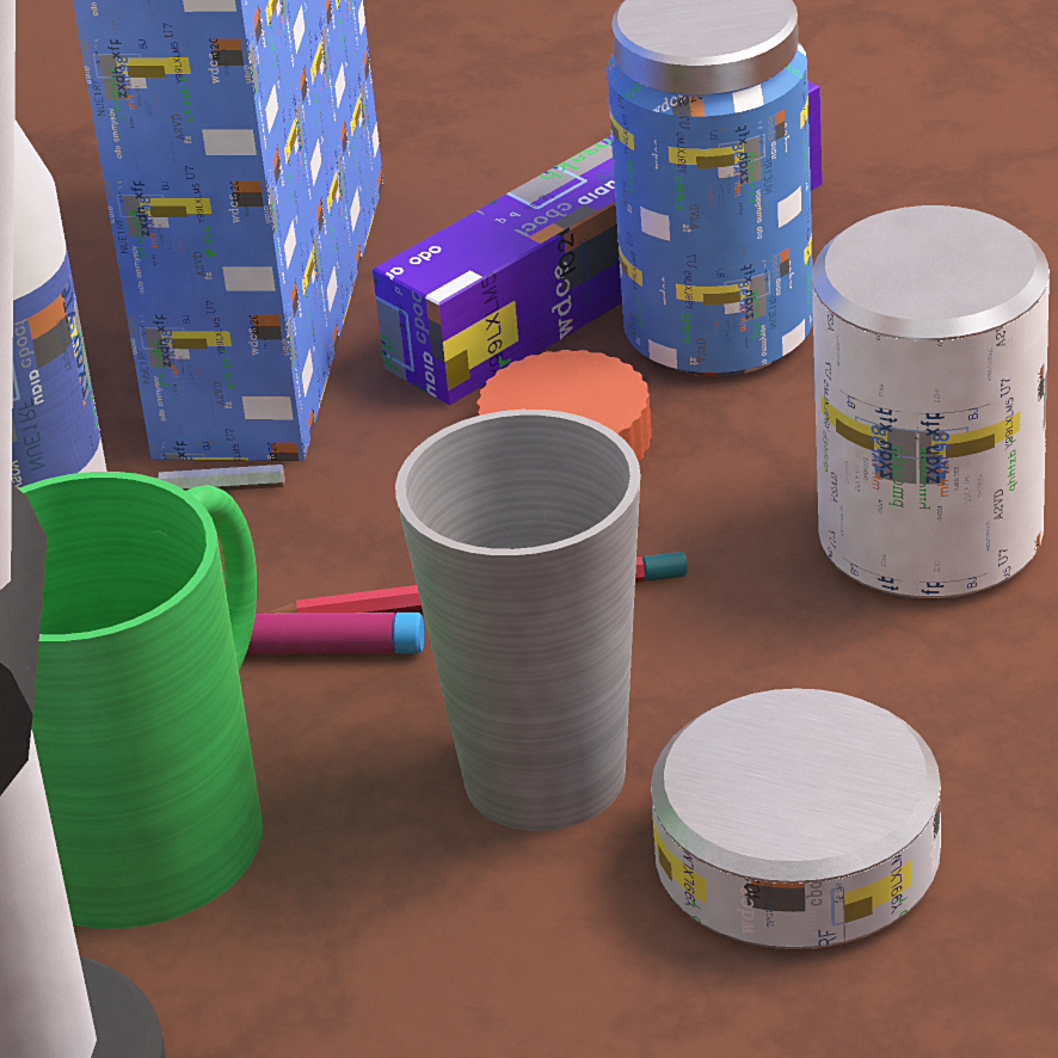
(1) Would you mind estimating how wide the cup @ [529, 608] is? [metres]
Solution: roughly 0.061 m
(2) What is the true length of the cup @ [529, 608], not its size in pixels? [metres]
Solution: roughly 0.129 m
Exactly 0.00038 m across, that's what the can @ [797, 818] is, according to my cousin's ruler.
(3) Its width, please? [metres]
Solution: 0.00038 m can't be right. It looks like about 0.083 m.
